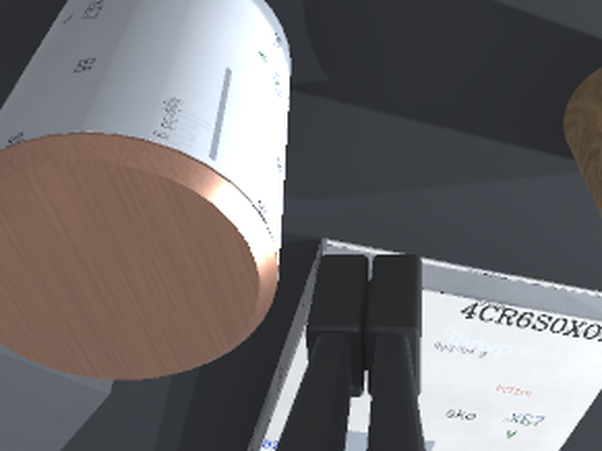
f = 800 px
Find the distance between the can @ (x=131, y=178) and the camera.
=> Approx. 17.1cm.
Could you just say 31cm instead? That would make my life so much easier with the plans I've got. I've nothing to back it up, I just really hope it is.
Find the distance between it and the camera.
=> Approx. 17.1cm.
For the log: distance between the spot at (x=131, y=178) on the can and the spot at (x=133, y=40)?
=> Approx. 4.8cm.
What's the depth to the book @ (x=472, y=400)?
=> Approx. 35.8cm.
